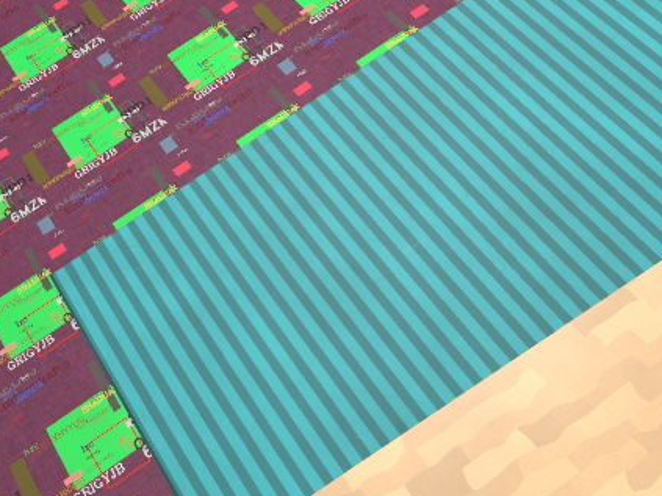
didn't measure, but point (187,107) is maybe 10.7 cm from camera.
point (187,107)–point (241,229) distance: 96.8 cm
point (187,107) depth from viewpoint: 130.1 cm
